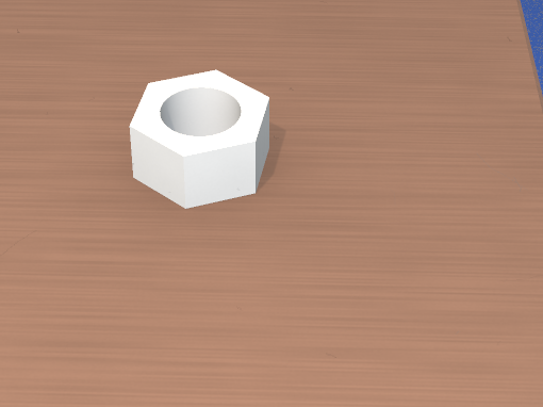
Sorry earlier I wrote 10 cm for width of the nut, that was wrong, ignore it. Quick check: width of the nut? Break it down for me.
Depth ≈ 40.4 cm
Endpoints: (131, 139), (268, 139)
Span in the image = 268 - 131 = 137 px
Focal length ≈ 1330 px
Real span = depth * span in the image / focal length = 40.4 * 137 / 1330 = 4.2 cm
